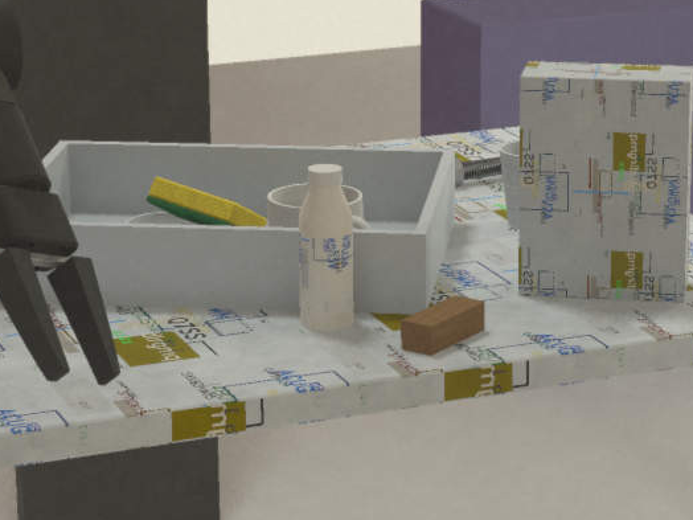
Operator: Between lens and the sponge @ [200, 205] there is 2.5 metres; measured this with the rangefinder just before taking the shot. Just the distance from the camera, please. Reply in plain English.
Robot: I'll go with the given 2.5 metres.
